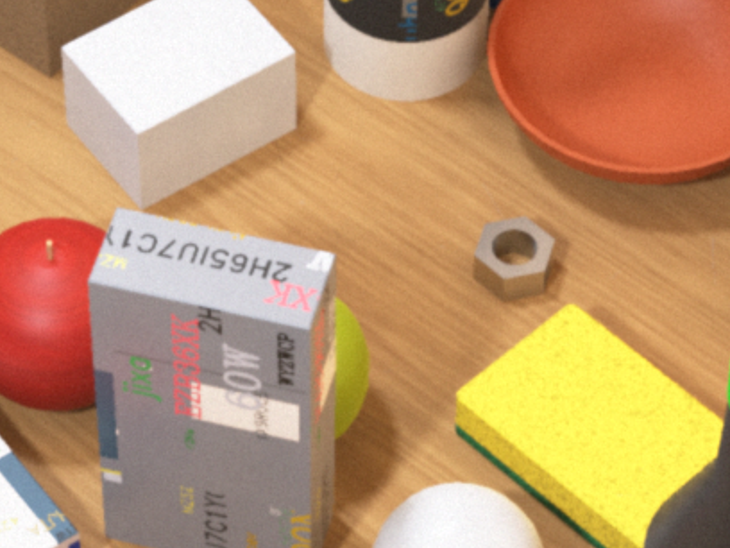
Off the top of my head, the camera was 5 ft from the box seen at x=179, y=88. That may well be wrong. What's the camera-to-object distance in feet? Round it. 6 ft
